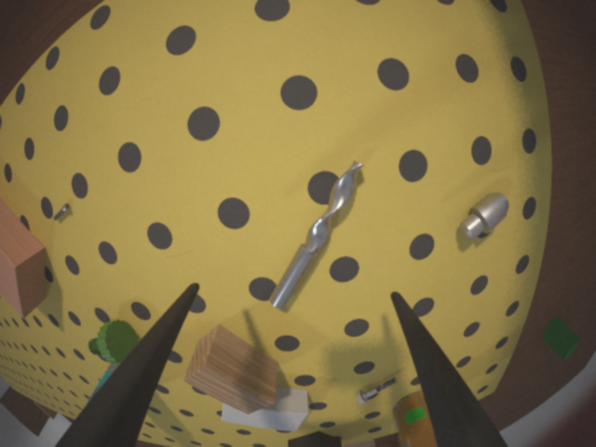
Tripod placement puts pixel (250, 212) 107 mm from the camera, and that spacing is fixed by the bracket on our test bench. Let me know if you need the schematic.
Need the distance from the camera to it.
107 mm
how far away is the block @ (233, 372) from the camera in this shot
109 mm
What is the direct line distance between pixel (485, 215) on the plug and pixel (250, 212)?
106 mm
